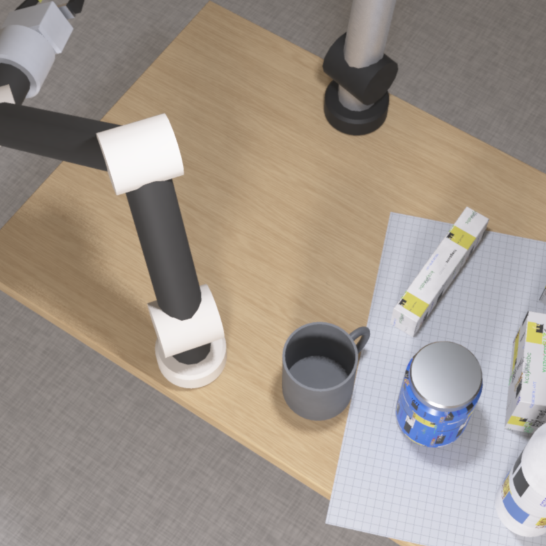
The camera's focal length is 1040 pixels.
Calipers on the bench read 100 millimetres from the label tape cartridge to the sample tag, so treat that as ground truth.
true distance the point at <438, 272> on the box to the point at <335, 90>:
321 millimetres
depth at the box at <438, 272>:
1311 millimetres
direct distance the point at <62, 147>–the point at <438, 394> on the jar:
489 millimetres
